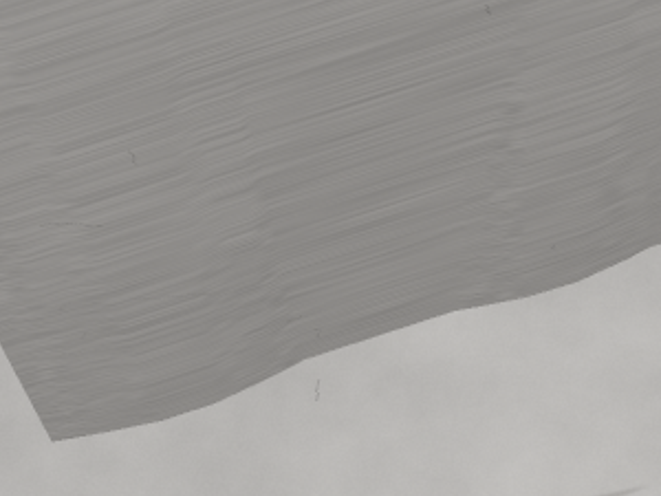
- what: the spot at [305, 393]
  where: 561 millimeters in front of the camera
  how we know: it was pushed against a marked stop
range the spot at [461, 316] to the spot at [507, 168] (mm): 247
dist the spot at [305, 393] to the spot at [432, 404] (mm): 33
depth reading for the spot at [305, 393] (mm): 561
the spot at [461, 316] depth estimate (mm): 567
